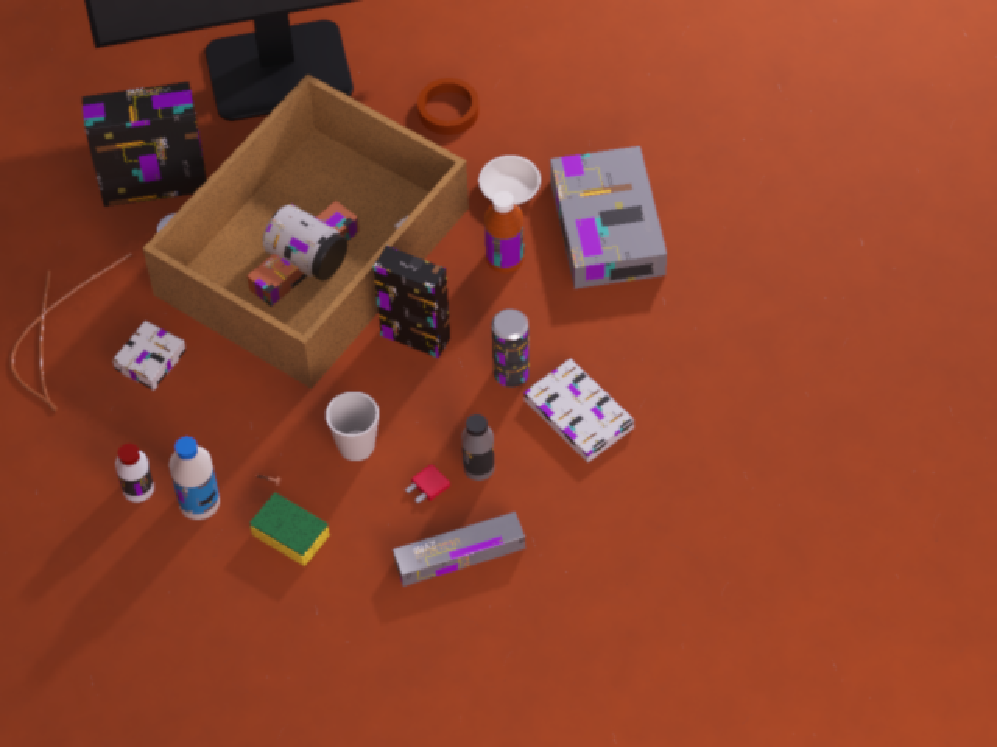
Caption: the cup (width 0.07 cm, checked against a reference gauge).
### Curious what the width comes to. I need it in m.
That 0.07 cm doesn't fit this picture. I'd estimate 0.07 m.

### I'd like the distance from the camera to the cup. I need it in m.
about 3.71 m

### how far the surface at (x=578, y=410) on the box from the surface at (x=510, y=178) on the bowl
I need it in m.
about 0.45 m

